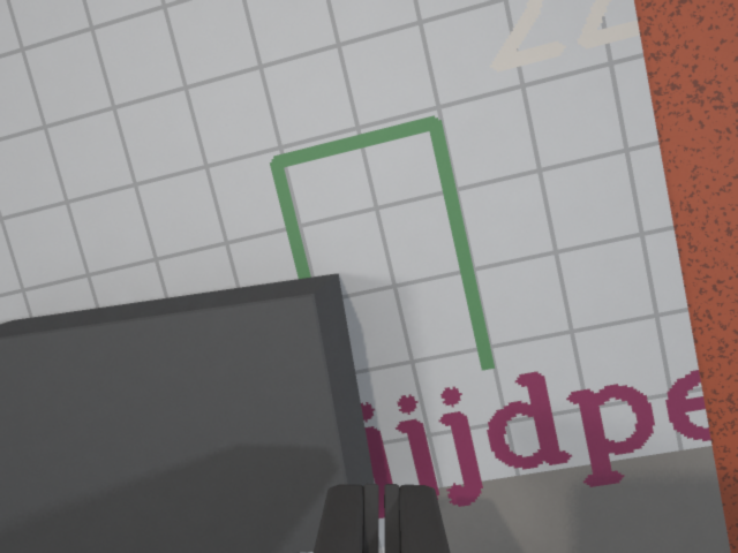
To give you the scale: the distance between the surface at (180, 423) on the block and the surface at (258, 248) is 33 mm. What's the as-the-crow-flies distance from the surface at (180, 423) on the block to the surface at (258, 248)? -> Using the given value, 33 mm.
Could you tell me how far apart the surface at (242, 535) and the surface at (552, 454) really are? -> I get 54 mm.
